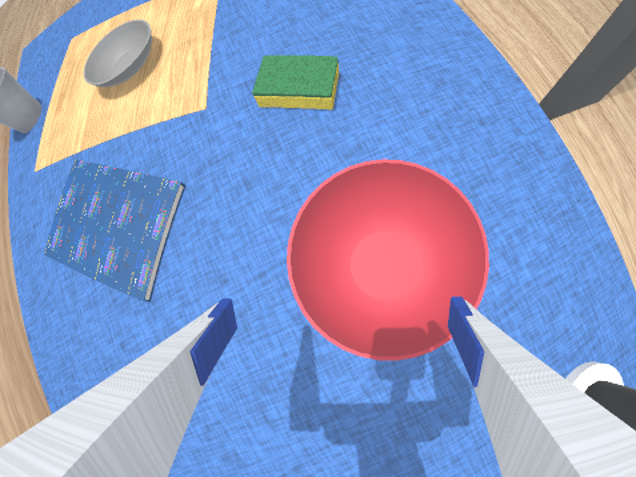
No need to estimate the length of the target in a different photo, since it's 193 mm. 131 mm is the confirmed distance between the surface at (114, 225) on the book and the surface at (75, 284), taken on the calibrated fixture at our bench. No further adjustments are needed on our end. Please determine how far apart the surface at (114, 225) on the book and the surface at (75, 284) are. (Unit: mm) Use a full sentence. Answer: Measured point to point, the surface at (114, 225) on the book and the surface at (75, 284) are 131 mm apart.
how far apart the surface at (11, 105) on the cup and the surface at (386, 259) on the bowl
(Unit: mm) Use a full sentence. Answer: The distance from the surface at (11, 105) on the cup to the surface at (386, 259) on the bowl is 784 mm.
